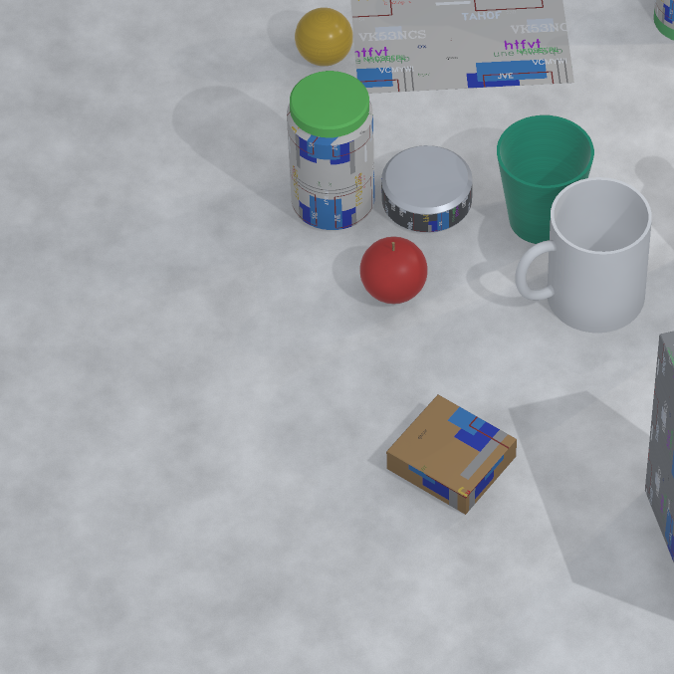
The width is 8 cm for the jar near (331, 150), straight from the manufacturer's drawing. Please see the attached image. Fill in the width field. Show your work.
True size = 8.0 cm (as stated)
There's nothing to calculate: the width is 8.0 cm.
